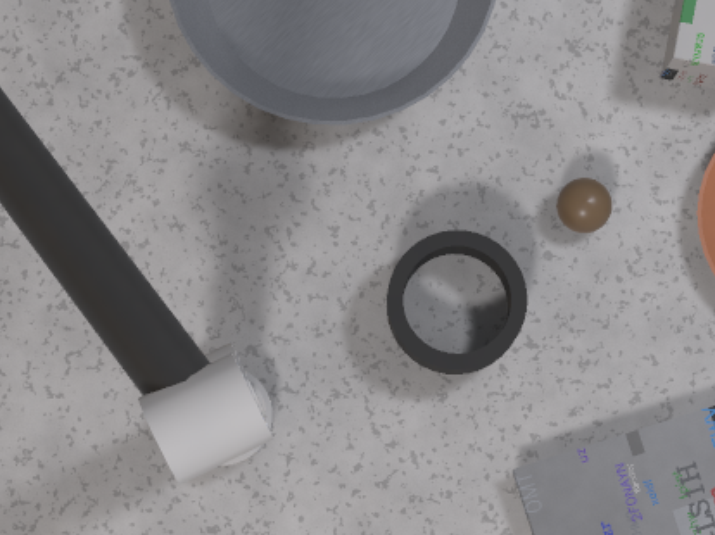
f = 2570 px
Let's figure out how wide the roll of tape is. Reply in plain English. The span of the roll of tape from edge to edge is 0.1 metres.
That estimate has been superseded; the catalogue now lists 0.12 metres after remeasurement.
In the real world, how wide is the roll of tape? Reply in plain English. The roll of tape measures 0.12 metres across.
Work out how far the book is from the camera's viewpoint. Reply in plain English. Relative to the camera, the book sits at a depth of 2.24 metres.
